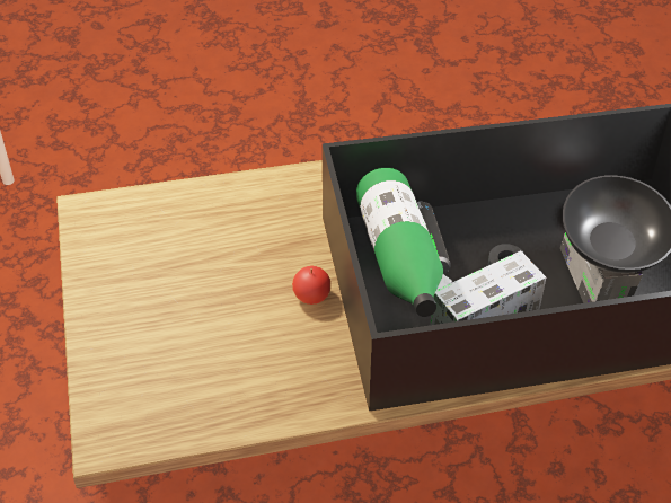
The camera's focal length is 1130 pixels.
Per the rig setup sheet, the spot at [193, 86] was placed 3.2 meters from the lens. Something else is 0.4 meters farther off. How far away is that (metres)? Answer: 3.6
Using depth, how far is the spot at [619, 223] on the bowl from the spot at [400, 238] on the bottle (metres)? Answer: 0.37
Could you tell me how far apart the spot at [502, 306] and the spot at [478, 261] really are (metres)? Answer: 0.19
